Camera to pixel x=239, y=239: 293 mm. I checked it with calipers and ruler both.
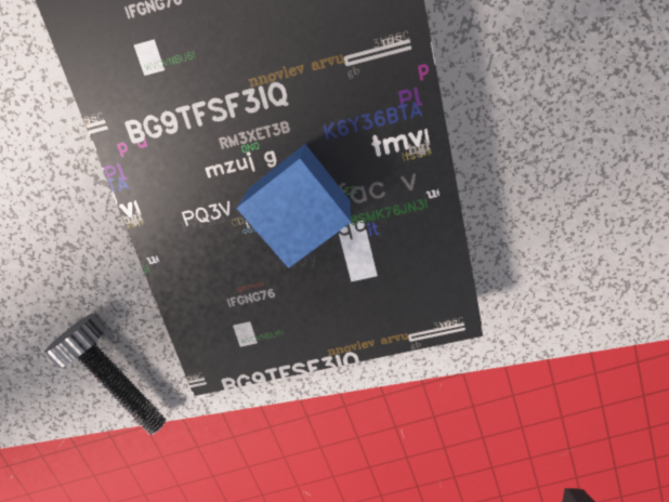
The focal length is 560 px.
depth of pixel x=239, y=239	293 mm
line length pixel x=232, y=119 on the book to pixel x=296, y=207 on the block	59 mm
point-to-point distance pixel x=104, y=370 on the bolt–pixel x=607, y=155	320 mm
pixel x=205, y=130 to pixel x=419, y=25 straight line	112 mm
